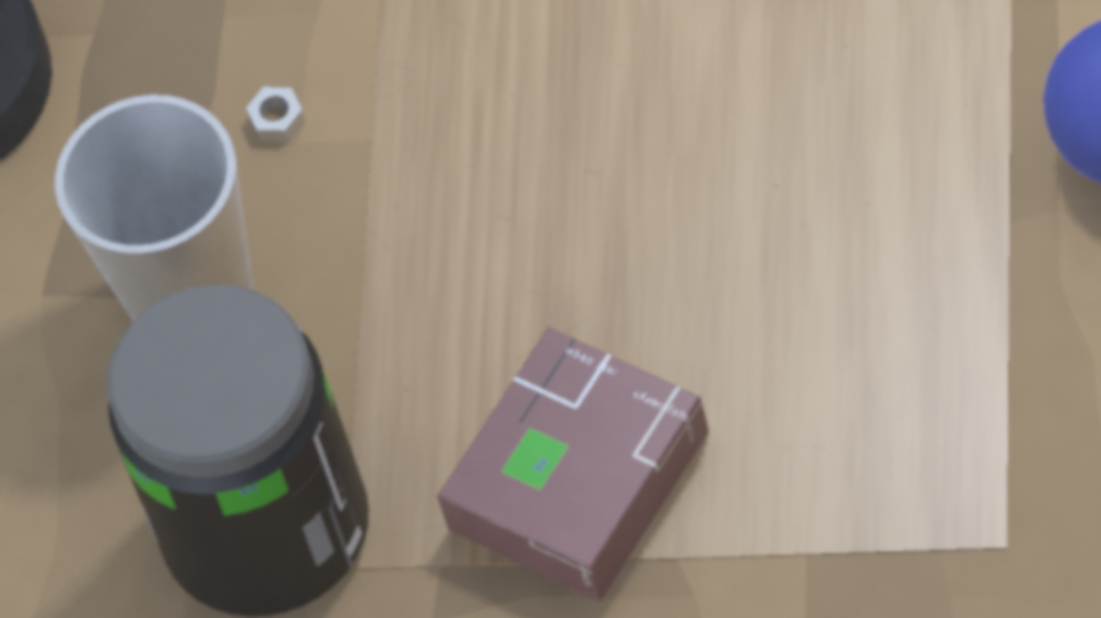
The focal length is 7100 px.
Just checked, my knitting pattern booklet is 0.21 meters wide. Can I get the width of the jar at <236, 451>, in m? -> 0.08 meters.
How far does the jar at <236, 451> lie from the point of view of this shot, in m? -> 2.59 meters.
